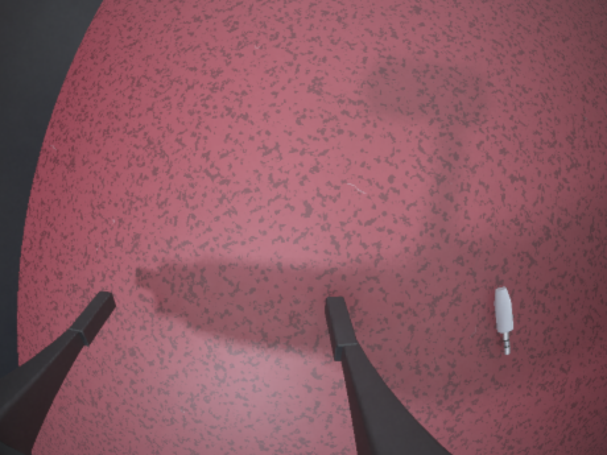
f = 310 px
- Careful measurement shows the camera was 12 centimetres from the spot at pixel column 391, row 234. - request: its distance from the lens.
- 12 centimetres.
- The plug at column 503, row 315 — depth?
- Roughly 10.6 centimetres.
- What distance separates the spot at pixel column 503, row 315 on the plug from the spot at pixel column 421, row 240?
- Roughly 4.9 centimetres.
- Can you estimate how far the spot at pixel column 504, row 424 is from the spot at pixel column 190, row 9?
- Roughly 28.2 centimetres.
